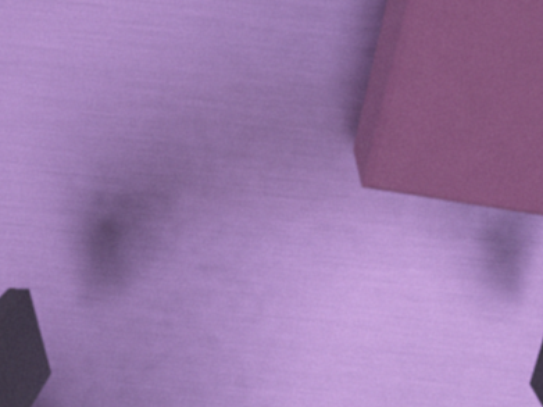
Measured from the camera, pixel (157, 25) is 87 mm away.
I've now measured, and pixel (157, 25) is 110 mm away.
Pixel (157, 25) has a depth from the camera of 110 mm.
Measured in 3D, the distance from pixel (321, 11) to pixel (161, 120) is 43 mm.
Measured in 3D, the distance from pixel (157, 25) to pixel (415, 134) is 60 mm.
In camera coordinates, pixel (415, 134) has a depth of 92 mm.
